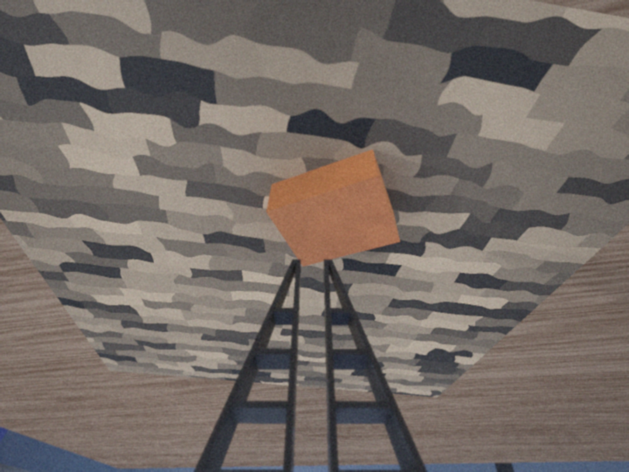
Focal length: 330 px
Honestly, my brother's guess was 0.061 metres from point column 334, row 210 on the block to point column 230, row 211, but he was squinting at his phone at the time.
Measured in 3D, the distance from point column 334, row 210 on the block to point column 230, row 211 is 0.054 metres.
